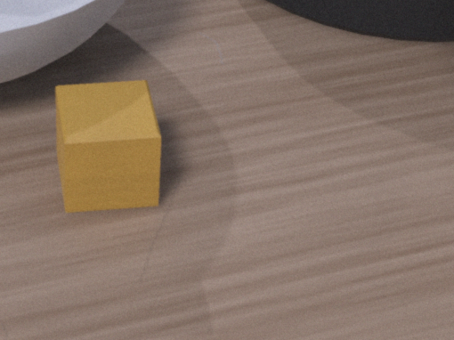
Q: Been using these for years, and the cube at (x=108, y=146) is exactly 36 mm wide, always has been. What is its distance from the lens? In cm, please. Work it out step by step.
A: Actual size = 3.6 cm (as stated)
Endpoints: (57, 149), (160, 142)
Apparent size = sqrt((160 - 57)^2 + (149 - 142)^2) = 103 px
Focal length ≈ 1340 px
Distance = focal length * actual size / apparent size = 1340 * 3.6 / 103 = 46.8 cm
